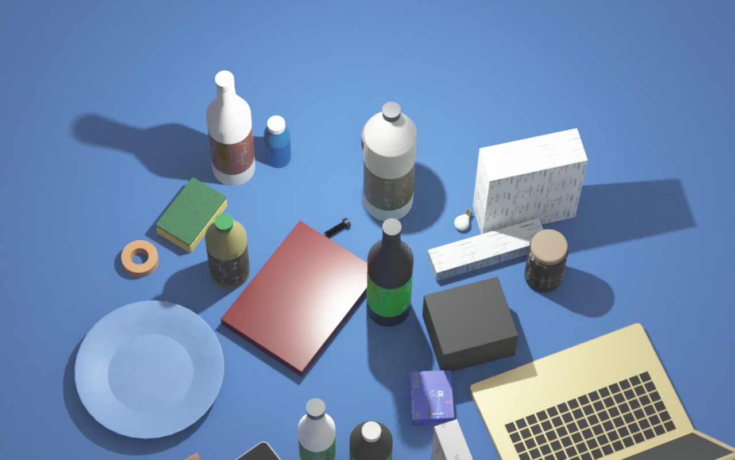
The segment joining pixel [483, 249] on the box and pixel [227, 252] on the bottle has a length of 0.4 meters.
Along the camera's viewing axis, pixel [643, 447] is 3.3 meters out.
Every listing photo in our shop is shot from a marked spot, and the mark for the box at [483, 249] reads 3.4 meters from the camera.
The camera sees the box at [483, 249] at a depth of 3.4 meters.
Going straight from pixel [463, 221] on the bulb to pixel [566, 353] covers 0.3 meters.
